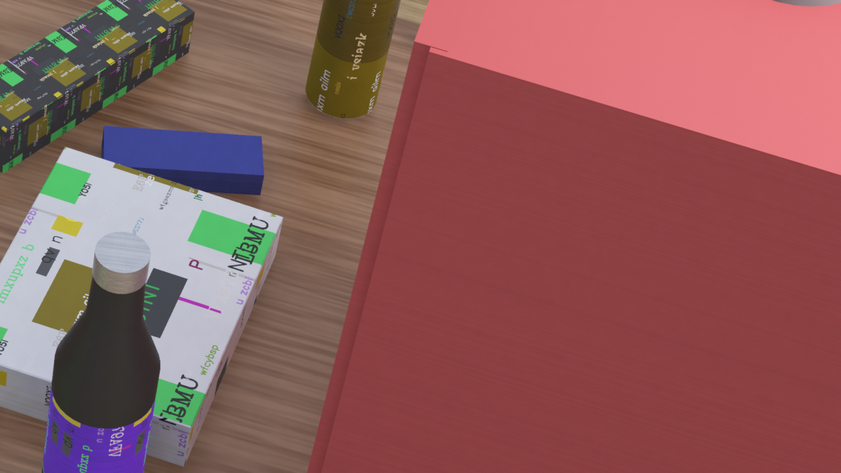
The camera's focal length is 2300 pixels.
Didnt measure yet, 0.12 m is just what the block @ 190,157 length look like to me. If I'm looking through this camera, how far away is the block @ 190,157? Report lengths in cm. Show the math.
Actual span ≈ 11.2 cm
Endpoints: (101, 155), (263, 166)
Span in the image = sqrt((263 - 101)^2 + (166 - 155)^2) = 162 px
Distance = focal length * actual span / span in the image = 2300 * 11.2 / 162 = 159.0 cm
